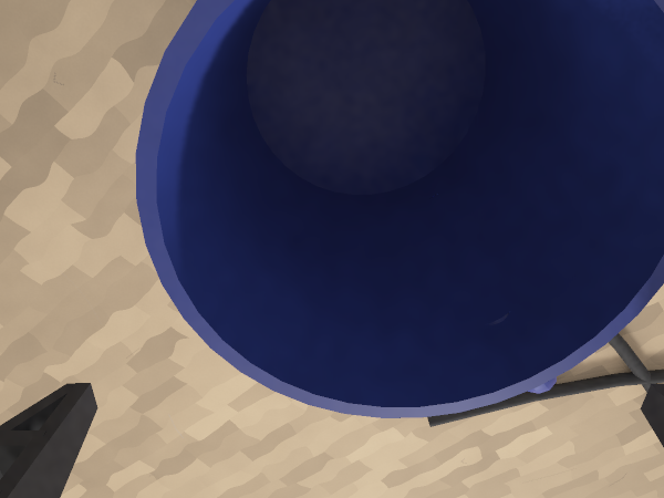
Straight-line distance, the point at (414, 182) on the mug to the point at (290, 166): 47 mm.
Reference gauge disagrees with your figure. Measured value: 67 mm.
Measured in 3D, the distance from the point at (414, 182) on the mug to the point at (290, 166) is 67 mm.
